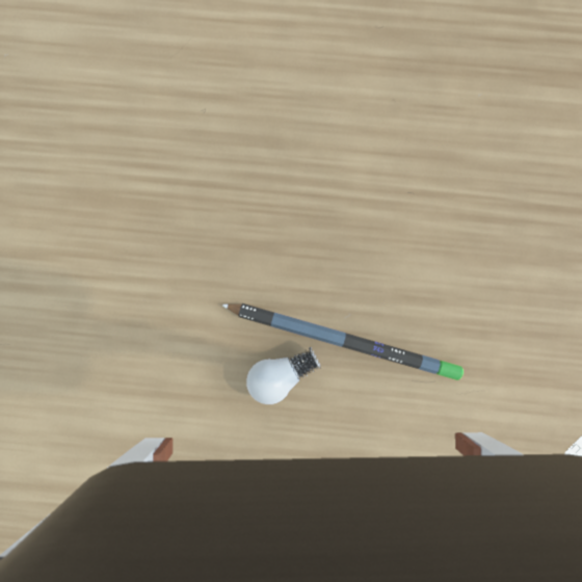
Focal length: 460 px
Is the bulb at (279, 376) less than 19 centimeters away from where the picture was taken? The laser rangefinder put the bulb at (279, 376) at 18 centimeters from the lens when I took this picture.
Yes.
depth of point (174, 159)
19.7 centimeters.
